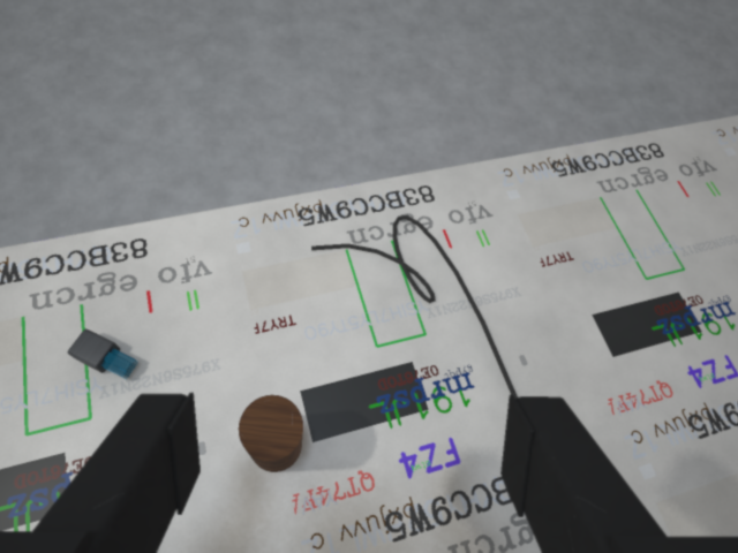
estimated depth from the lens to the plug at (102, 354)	28.7cm.
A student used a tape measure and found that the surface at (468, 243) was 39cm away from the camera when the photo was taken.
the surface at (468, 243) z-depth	39cm.
